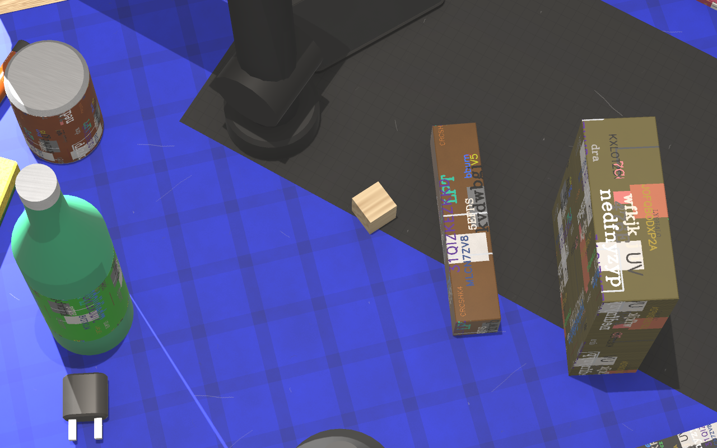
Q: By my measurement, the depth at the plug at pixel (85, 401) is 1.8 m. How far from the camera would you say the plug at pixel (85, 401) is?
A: 1.8 m.
